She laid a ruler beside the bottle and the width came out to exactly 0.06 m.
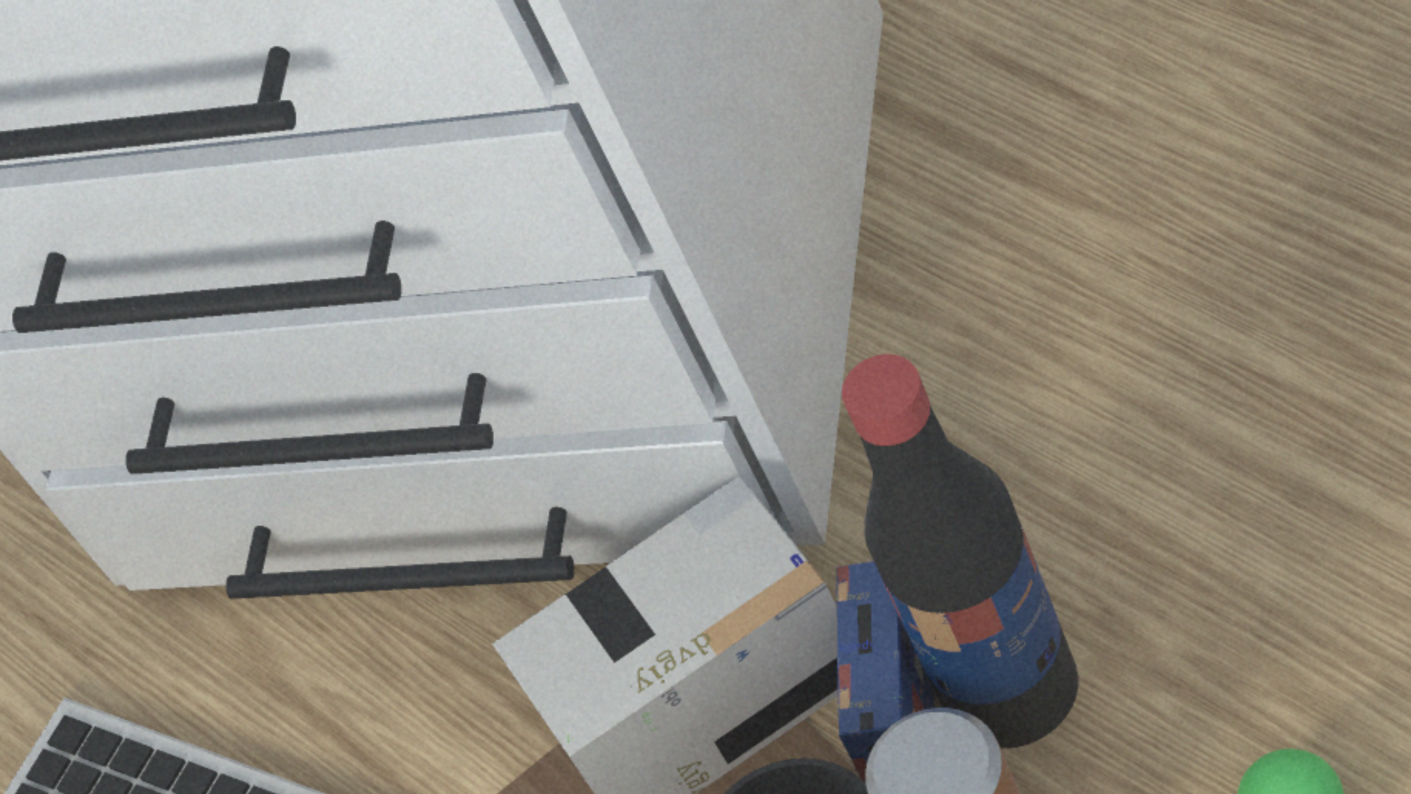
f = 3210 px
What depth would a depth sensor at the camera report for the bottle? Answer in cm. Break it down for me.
Physical size ≈ 6.0 cm (your figure)
Edge pixels: (881, 578), (1020, 522)
Size in pixels = √((1020 - 881)² + (578 - 522)²) = 150 px
Distance from the camera = focal length · physical size / size in pixels = 3210 · 6.0 / 150 = 128.4 cm
